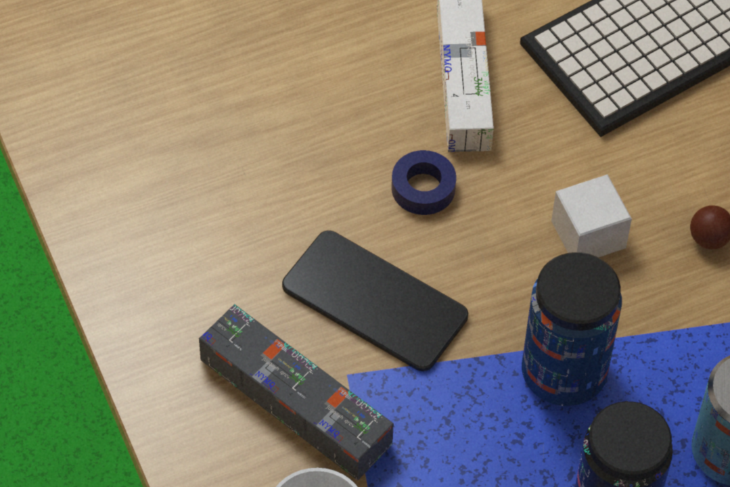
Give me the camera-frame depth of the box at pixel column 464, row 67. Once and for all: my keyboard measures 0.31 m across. Around 2.24 m.
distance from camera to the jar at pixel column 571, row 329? I'd say 1.98 m.
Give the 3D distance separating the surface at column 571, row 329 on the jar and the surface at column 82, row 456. Around 1.22 m.
